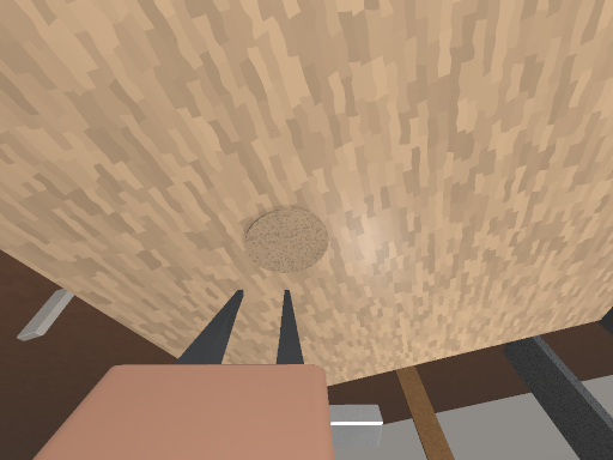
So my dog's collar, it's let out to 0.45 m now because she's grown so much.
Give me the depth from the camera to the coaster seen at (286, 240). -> 0.272 m.
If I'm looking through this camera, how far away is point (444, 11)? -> 0.165 m.
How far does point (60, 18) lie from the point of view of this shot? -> 0.148 m.
